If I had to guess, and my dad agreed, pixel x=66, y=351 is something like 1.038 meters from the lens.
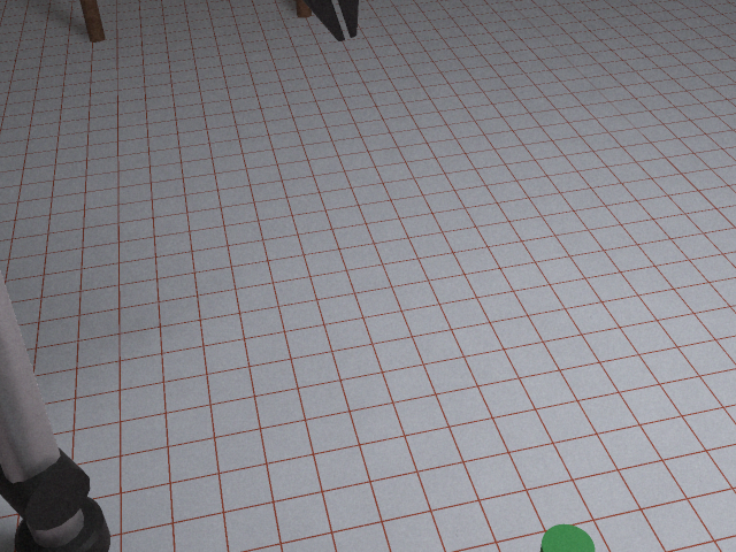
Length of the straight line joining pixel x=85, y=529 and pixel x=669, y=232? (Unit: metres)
0.732 meters
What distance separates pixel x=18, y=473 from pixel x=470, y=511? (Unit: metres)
0.362 meters
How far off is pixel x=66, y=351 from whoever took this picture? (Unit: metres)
0.902 meters
